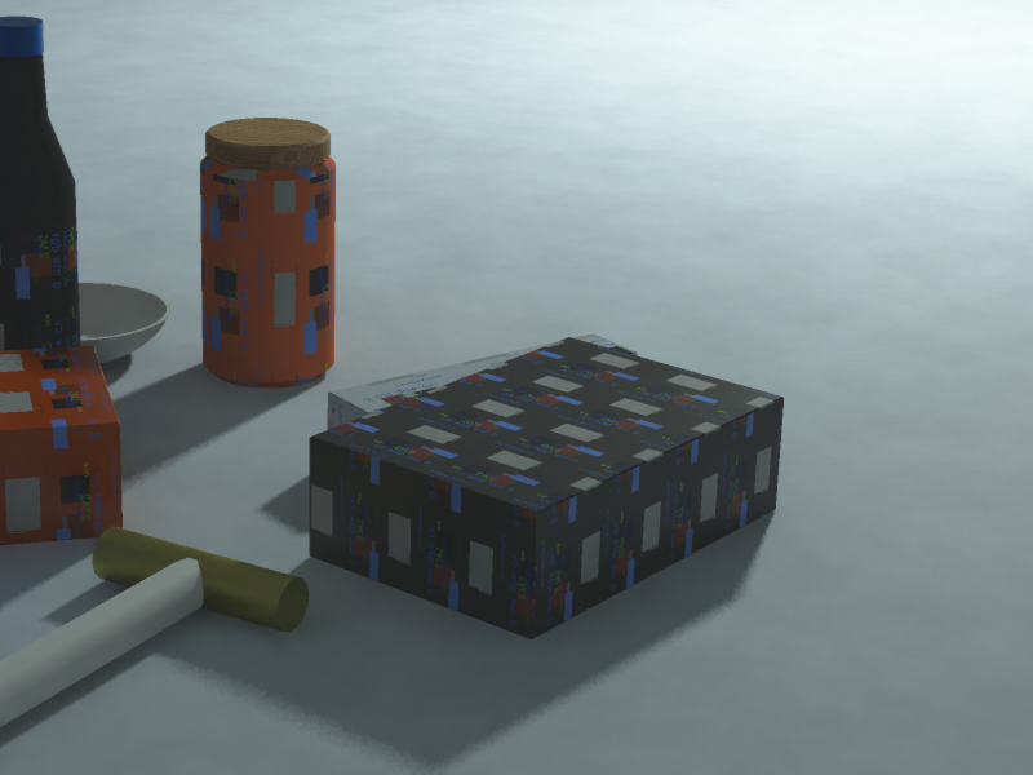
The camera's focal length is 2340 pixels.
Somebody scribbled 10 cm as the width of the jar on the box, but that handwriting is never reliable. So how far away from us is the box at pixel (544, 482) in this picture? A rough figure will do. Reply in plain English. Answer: It's about 113 cm away.
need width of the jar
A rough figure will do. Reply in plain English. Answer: 8 cm
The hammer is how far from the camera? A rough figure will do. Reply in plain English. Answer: About 108 cm.
